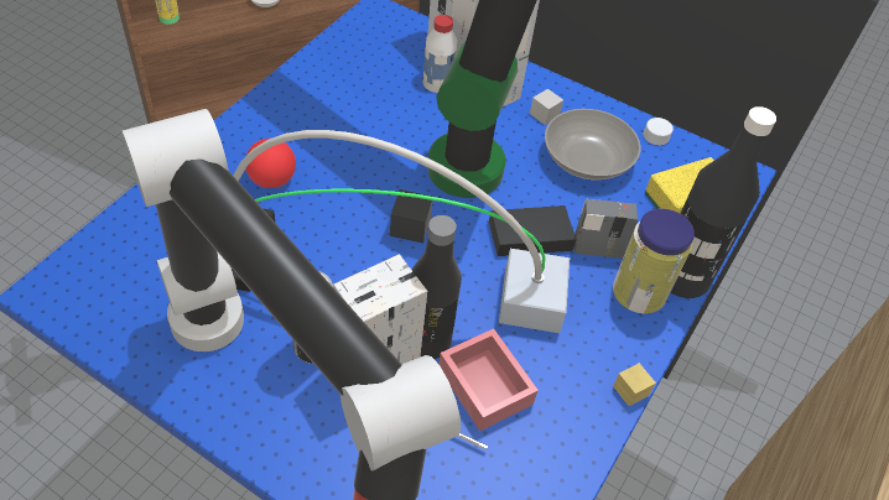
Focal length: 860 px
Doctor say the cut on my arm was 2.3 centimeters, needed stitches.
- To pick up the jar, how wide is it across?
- approximately 7.1 centimeters
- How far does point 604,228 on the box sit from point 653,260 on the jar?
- approximately 11.5 centimeters
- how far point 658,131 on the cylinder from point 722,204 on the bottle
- approximately 34.3 centimeters
